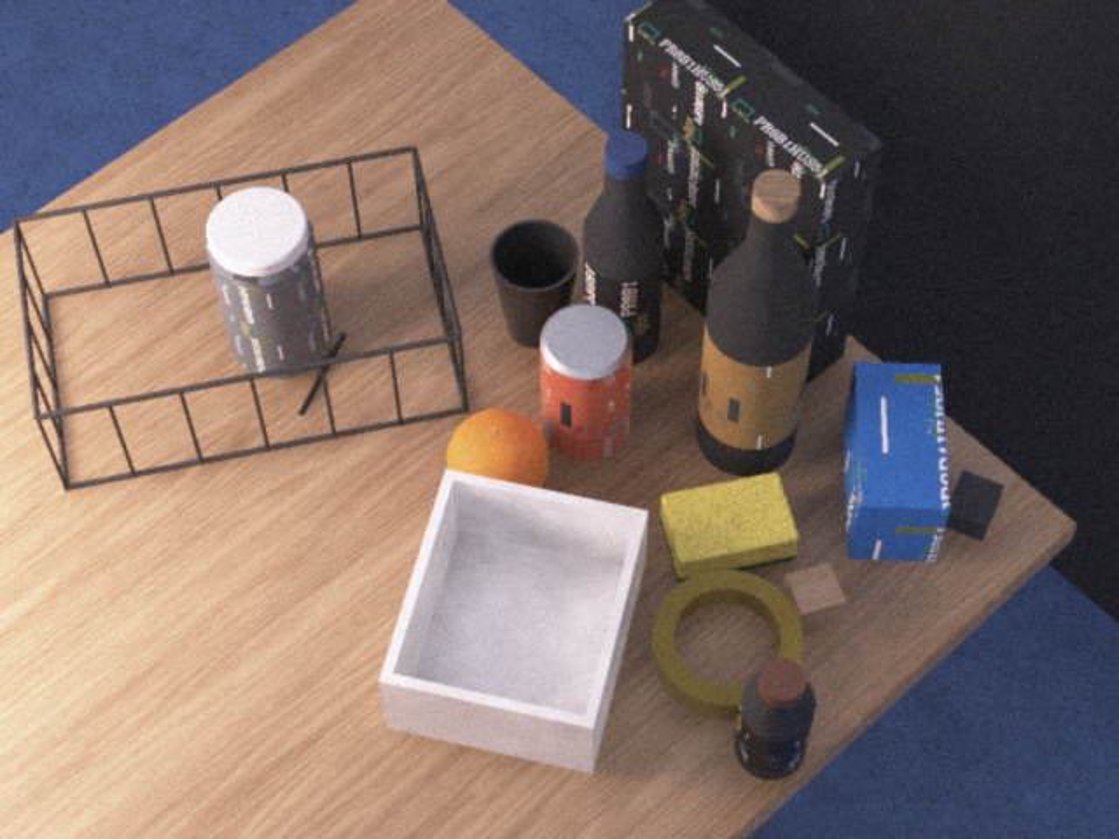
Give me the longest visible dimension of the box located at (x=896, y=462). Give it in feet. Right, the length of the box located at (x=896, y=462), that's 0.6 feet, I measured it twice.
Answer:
0.6 feet.
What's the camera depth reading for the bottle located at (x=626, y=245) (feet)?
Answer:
Approximately 6.3 feet.
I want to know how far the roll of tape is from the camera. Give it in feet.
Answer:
Approximately 6.3 feet.
